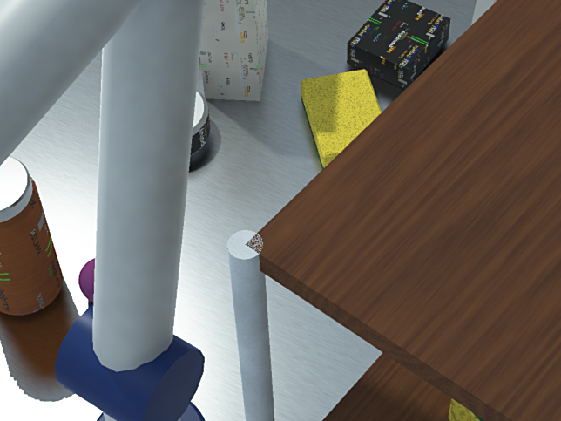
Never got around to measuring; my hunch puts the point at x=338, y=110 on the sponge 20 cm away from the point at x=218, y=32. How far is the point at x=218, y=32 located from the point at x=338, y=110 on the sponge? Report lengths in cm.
14.2 cm.
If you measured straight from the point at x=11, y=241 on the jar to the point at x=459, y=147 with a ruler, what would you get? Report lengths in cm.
54.4 cm.
